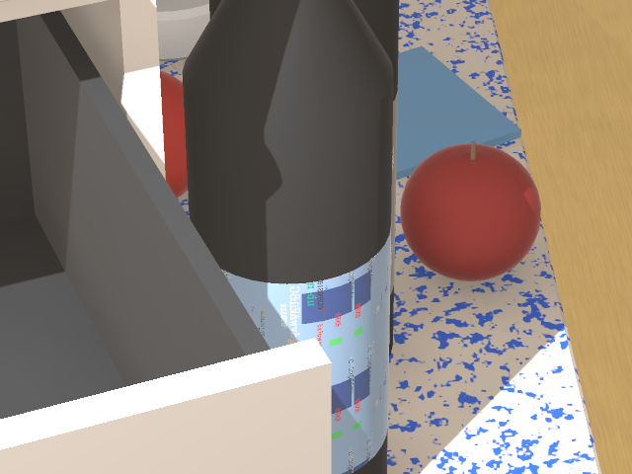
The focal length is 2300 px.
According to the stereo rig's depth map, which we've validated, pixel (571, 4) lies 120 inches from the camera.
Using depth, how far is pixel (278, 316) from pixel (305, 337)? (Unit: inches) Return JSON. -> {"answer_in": 0.6}
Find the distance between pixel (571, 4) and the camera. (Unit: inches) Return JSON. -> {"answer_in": 120}
